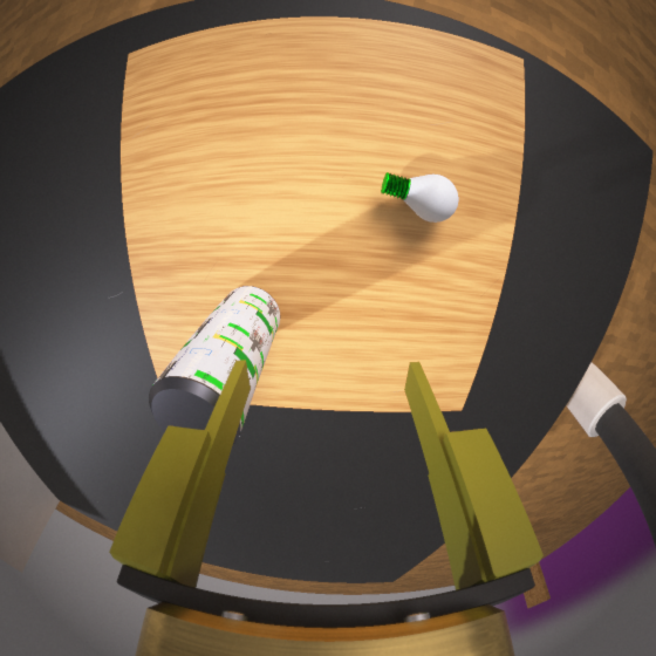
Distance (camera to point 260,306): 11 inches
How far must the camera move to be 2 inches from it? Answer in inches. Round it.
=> That comes to 9 inches.
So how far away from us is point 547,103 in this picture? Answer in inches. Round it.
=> 8 inches from the camera.
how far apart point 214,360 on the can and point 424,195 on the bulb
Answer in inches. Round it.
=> I get 8 inches.
